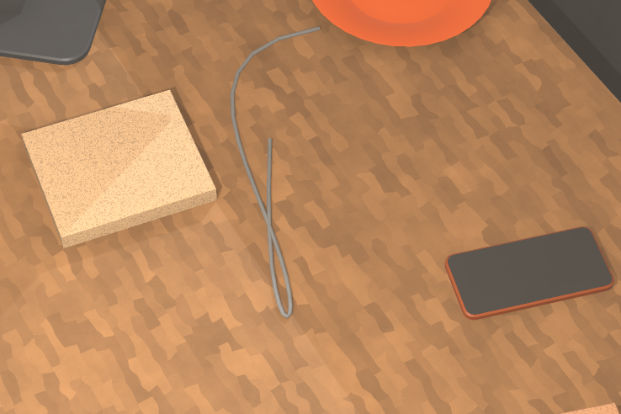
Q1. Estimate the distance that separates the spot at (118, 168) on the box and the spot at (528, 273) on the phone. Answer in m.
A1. 0.41 m

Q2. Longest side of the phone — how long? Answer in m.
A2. 0.15 m

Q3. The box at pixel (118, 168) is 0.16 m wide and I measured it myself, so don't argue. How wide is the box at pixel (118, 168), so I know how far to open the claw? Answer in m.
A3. 0.16 m

